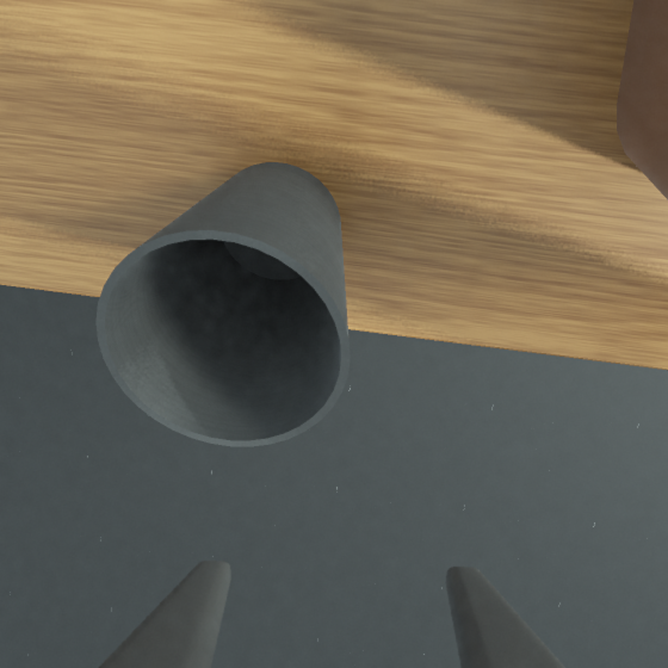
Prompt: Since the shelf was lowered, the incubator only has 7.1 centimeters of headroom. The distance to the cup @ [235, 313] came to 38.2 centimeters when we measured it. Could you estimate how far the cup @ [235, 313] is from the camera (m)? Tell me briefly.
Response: You said it's 0.382 m.

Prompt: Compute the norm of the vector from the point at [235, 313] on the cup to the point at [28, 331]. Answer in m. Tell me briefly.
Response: I get 1.277 m.

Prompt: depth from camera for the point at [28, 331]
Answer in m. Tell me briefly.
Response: It's 1.489 m away.

